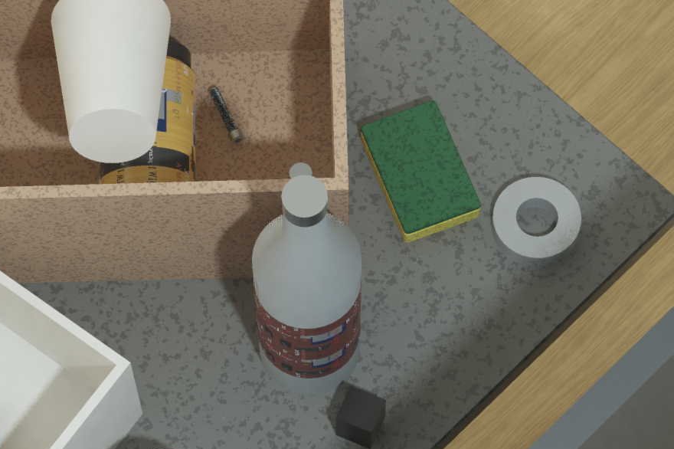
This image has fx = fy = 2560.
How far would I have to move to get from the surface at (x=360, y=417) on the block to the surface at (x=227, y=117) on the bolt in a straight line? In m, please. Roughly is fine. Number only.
0.3

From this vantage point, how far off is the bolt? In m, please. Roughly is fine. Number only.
2

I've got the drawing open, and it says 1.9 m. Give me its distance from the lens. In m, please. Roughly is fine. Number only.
1.9

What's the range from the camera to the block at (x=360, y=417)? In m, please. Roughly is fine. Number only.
1.8

